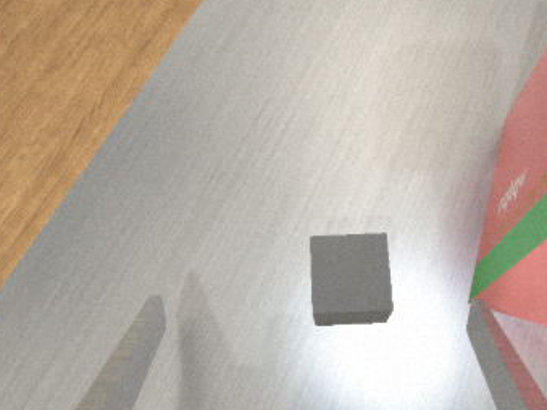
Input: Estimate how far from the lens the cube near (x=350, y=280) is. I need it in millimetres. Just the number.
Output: 123
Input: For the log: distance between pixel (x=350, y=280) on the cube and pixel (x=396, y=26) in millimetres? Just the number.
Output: 108
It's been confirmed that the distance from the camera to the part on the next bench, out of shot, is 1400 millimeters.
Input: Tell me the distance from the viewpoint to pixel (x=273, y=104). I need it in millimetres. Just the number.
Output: 172
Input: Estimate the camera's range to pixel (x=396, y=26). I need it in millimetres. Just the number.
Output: 180
